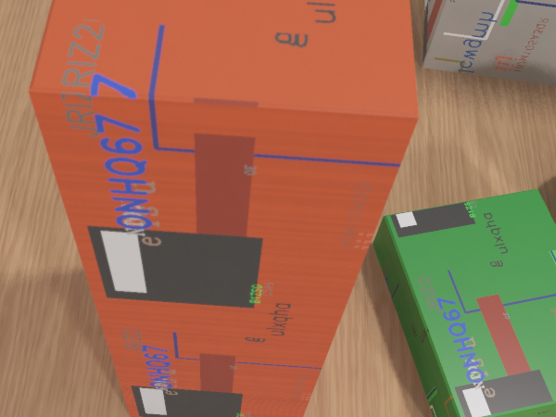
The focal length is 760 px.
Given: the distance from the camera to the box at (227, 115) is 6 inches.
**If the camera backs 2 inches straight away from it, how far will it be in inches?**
That comes to 8 inches.

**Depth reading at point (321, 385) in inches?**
14.3 inches from the camera.

